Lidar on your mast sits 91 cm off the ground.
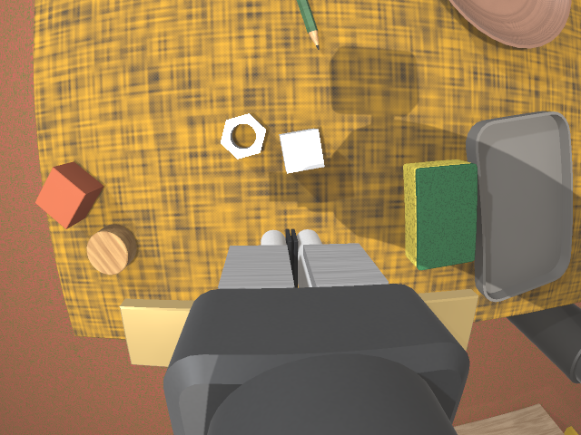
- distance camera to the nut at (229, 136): 28 cm
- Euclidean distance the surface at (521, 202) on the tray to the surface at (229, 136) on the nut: 29 cm
